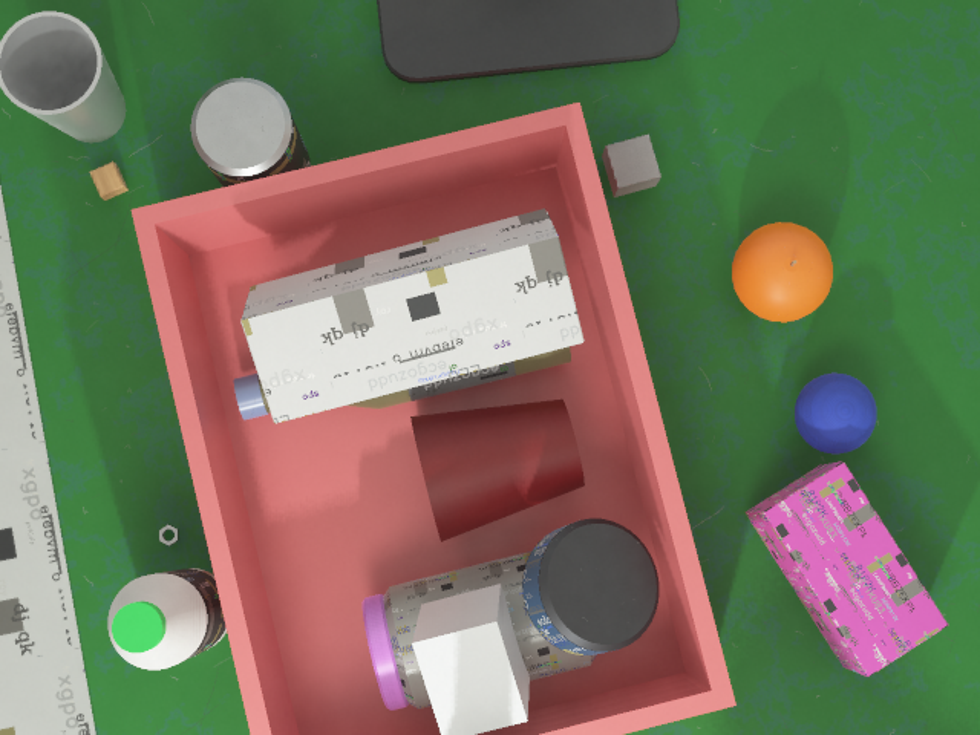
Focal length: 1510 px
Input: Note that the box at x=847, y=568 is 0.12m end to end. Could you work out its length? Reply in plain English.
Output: That's given as 0.12m.
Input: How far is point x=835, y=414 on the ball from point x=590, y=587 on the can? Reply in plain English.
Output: Straight line: 0.195m.
